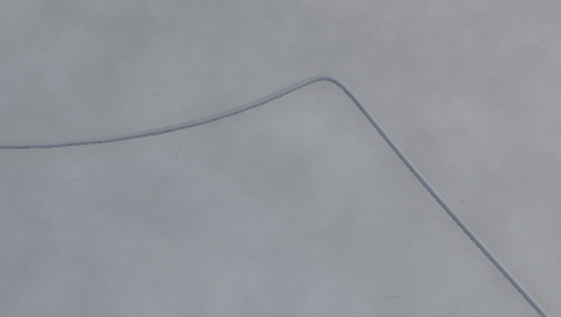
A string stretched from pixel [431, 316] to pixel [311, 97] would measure 19 centimetres.
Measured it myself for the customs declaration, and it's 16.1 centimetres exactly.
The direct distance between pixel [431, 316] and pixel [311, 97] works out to 16.1 centimetres.
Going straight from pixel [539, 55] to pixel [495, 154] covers 8.5 centimetres.
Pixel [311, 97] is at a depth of 41.4 centimetres.
